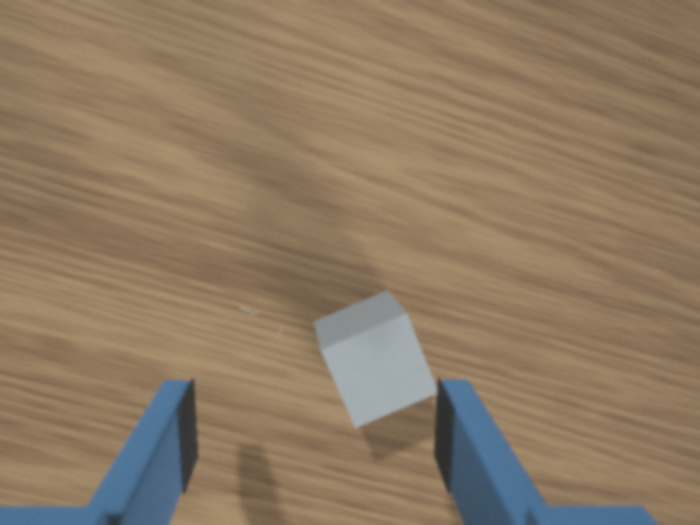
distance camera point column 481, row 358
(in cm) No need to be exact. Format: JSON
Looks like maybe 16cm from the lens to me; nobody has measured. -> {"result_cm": 19}
